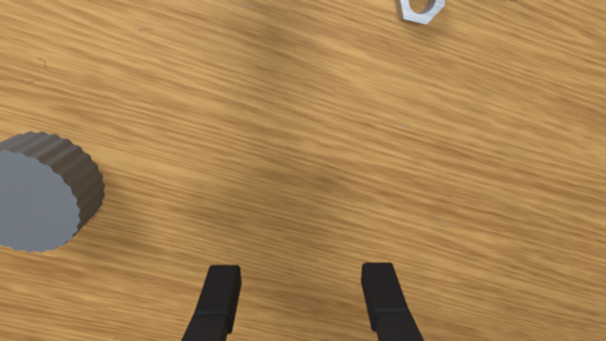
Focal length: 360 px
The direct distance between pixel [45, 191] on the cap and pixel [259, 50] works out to 5 inches.
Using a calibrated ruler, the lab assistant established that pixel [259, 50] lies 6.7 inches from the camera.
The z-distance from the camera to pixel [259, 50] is 6.7 inches.
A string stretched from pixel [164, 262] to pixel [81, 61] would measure 4.8 inches.
